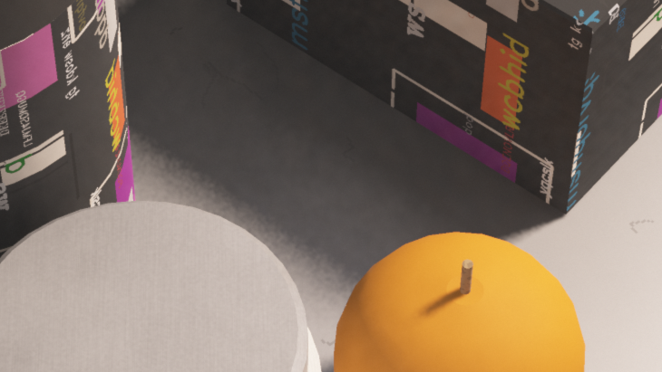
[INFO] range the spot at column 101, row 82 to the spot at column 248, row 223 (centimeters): 13
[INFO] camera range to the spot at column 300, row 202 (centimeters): 62
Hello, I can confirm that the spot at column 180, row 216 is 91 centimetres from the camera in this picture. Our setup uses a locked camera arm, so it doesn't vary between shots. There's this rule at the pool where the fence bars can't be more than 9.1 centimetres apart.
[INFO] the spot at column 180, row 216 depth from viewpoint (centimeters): 91
